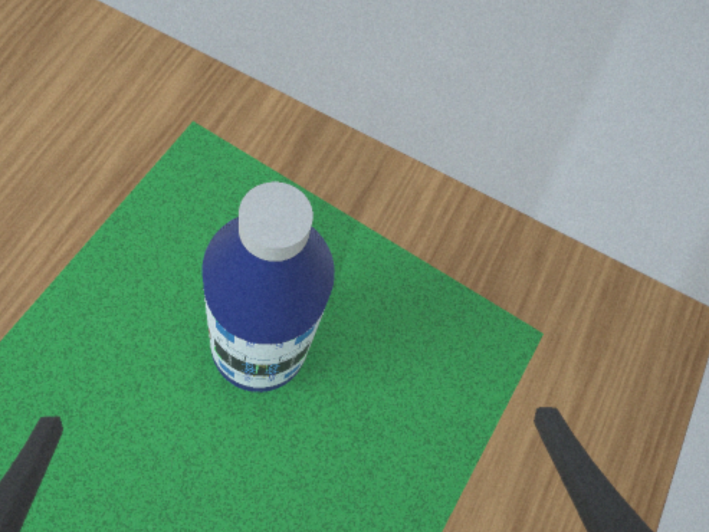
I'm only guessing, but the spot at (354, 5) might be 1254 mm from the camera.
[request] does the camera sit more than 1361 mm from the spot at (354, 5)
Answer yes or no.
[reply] Yes.
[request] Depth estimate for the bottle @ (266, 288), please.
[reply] 282 mm.
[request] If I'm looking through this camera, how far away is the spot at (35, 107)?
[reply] 474 mm.
